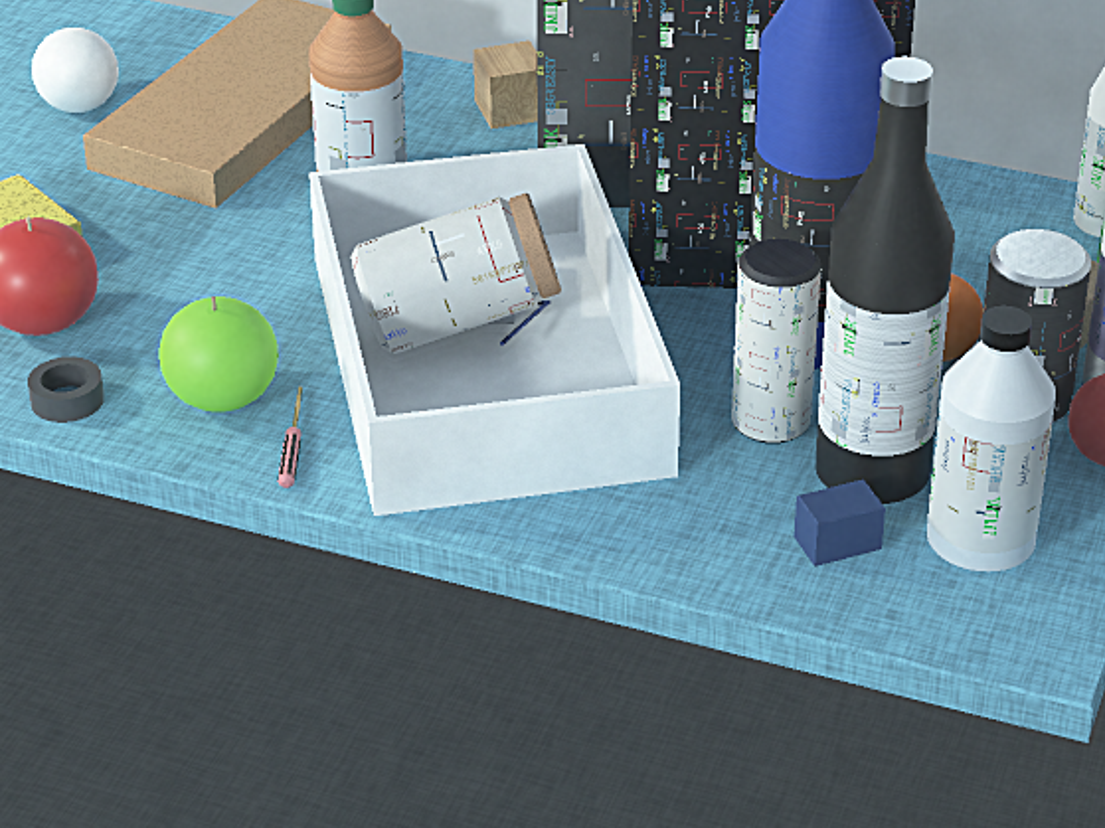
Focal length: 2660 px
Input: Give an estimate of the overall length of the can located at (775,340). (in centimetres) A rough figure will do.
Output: I make the can located at (775,340) about 14 cm.
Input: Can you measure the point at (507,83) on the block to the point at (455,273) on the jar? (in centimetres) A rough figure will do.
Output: It comes to 33 cm.
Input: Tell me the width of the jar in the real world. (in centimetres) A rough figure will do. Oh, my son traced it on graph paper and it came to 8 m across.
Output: It looks closer to 8 cm, so I'd double-check that 8 m.
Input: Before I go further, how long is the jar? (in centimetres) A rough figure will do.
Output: I'd say 13 cm.
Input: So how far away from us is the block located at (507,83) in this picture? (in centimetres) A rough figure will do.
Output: That's 207 cm.
